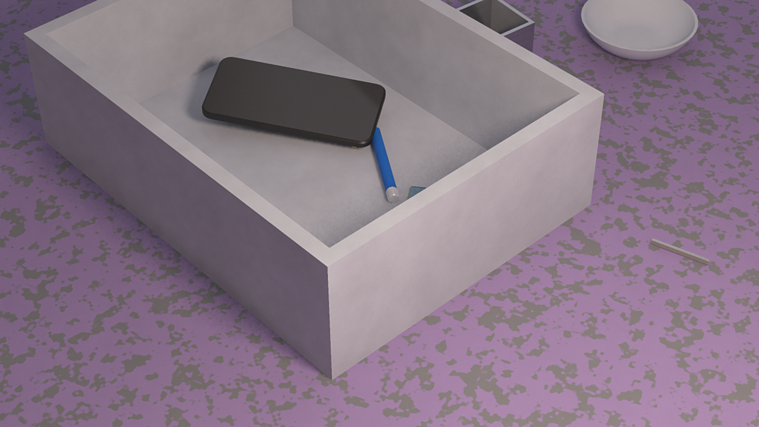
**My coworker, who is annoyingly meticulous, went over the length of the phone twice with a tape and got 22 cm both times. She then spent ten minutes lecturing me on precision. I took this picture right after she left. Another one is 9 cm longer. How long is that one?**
31 cm

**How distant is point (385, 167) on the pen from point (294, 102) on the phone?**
15.7 cm

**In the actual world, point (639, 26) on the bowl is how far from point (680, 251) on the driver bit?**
45.9 cm

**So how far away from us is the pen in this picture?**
172.7 cm

